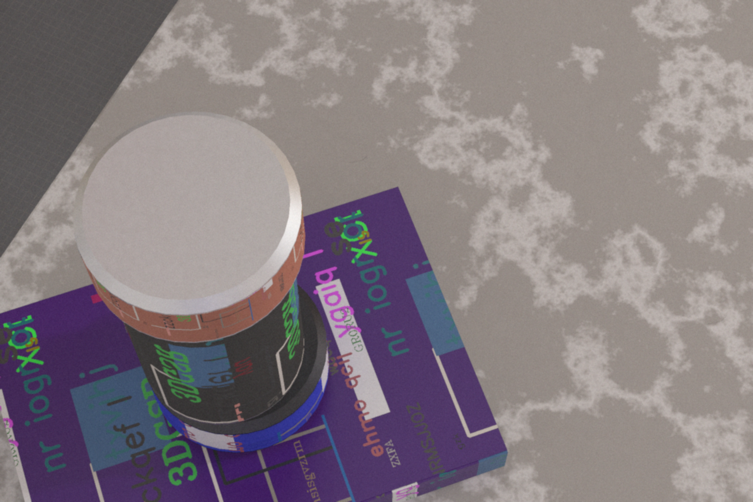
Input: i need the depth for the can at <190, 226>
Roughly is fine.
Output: 54cm
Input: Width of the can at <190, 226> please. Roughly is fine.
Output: 8cm
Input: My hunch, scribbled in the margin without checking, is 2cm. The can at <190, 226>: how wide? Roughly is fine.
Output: 8cm
